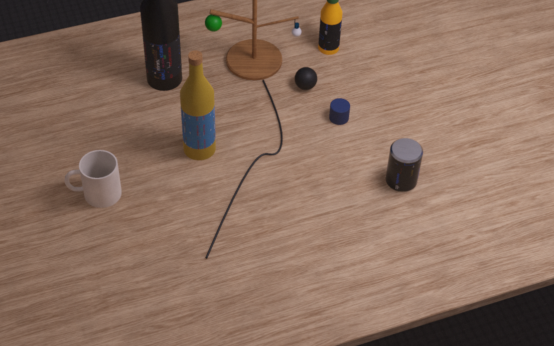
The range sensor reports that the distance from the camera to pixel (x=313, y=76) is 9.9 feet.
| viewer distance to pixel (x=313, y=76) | 9.9 feet |
